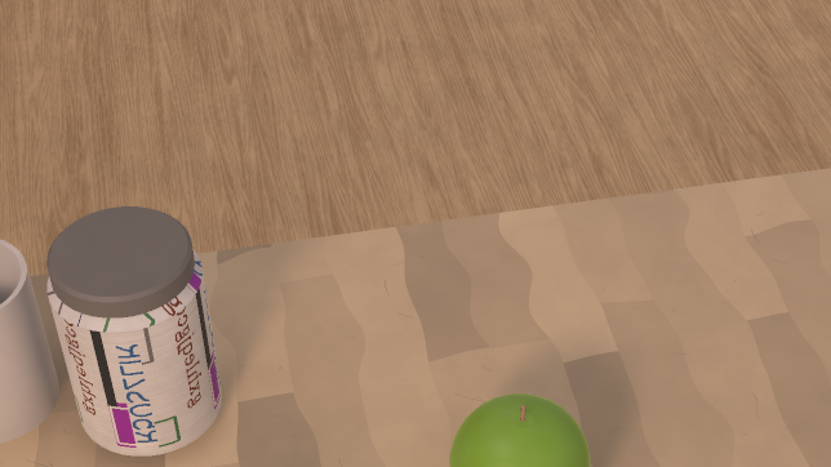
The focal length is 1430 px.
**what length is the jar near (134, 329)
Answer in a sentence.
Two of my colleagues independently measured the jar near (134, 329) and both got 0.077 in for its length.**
It looks closer to 5.5 in, so I'd double-check that 0.077 in.

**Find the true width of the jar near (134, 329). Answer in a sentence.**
It's about 3.1 in across.

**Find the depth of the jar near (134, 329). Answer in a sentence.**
It's 28.7 in away.

